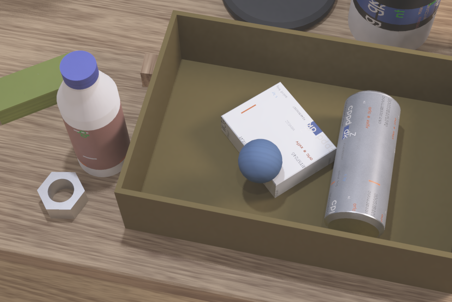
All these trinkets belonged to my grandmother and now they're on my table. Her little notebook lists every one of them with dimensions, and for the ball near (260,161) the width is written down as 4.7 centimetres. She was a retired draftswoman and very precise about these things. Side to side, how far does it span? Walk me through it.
True span ≈ 4.7 cm, as given
There's nothing to calculate: the width is 4.7 cm.
